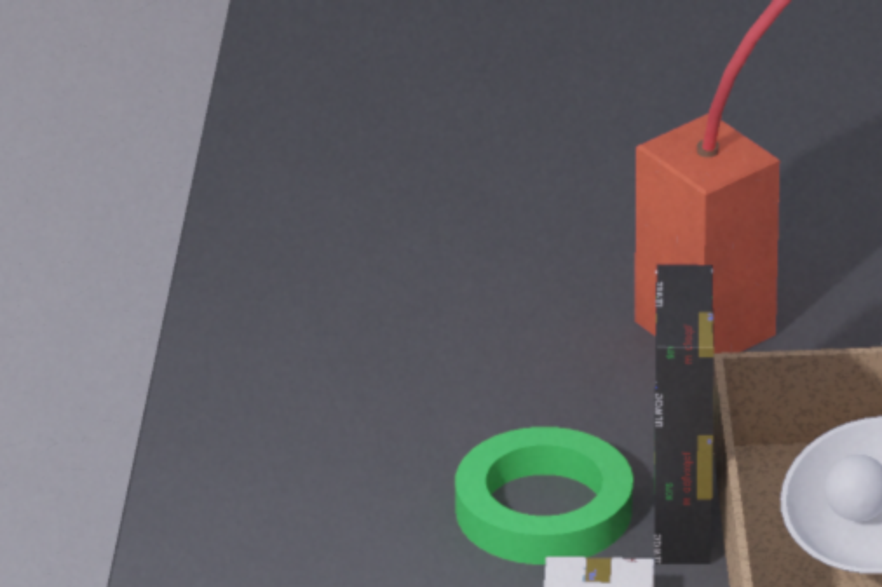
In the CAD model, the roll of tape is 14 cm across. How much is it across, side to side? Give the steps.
Physical span = 14.0 cm (from the question)
There's nothing to calculate: the width is 14.0 cm.
